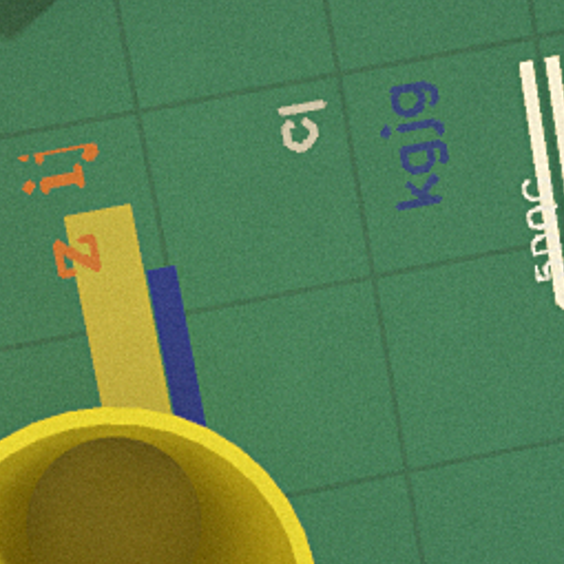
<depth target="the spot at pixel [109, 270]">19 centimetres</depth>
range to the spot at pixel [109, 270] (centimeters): 19
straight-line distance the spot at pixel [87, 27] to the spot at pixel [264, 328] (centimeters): 7
